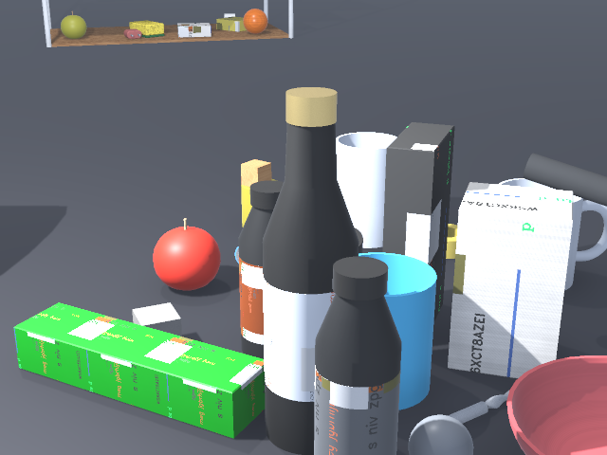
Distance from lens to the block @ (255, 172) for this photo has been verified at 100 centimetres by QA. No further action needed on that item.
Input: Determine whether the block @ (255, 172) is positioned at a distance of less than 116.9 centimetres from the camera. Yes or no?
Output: Yes
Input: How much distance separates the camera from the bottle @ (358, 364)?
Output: About 50.5 centimetres
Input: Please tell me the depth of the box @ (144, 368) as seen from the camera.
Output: About 65 centimetres
